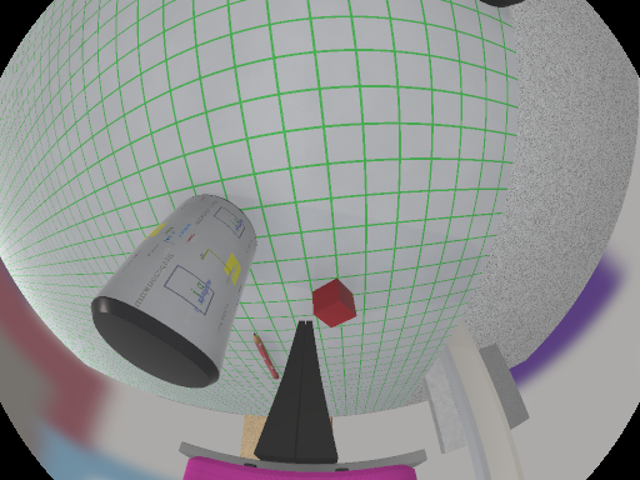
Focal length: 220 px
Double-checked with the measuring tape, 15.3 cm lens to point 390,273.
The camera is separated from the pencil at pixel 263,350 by 19.6 cm.
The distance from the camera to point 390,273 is 15.3 cm.
